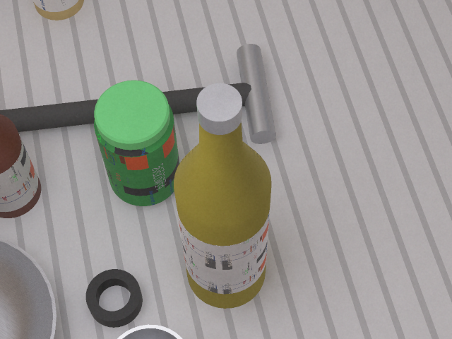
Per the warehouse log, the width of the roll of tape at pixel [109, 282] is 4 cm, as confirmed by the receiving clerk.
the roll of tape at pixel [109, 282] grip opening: 4 cm.
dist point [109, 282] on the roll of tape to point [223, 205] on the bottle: 17.7 cm.
